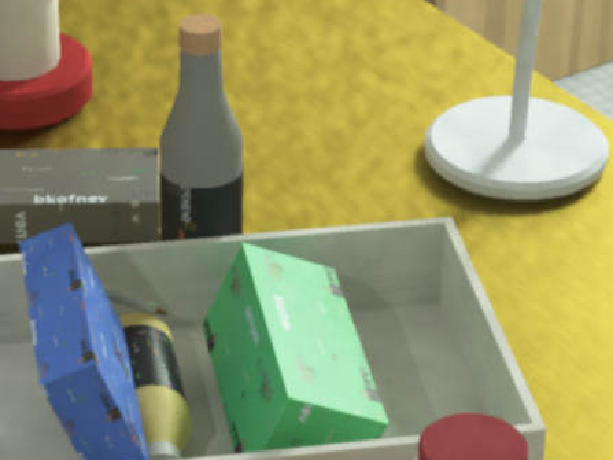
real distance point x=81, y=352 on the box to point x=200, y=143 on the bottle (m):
0.25
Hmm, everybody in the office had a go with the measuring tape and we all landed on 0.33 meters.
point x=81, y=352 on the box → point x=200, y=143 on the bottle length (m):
0.33
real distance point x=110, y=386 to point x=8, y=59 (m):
0.74
